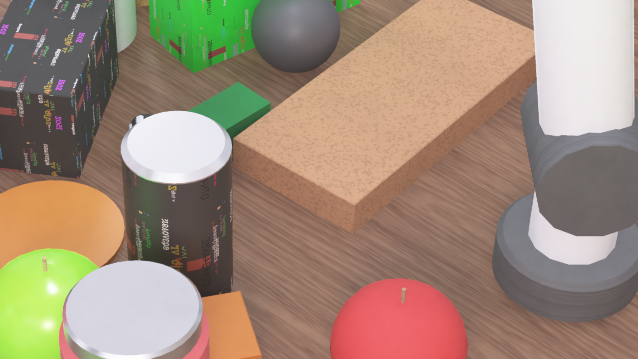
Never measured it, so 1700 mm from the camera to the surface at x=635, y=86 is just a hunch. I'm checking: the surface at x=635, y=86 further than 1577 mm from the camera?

nope

